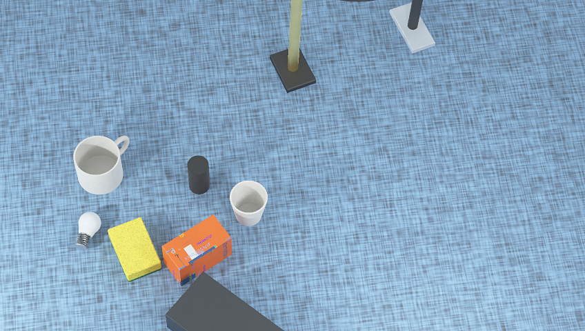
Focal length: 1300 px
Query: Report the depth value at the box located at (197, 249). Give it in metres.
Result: approx. 2.44 m
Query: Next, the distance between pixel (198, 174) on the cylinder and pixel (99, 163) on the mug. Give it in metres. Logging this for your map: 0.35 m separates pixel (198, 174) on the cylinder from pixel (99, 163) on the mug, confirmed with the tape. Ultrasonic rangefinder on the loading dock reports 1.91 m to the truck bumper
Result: 0.35 m
